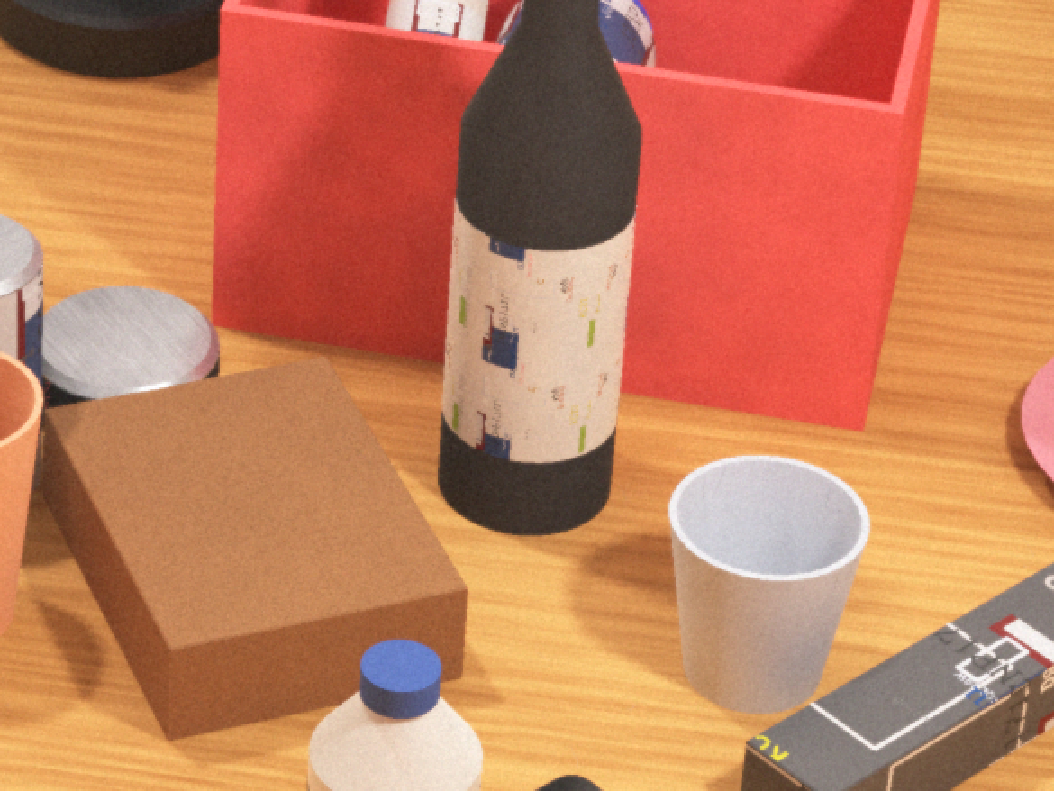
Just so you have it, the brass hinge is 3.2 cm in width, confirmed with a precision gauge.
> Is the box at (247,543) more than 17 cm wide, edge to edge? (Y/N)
N
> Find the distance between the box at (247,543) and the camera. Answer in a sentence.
The z-distance from the camera to the box at (247,543) is 195 cm.
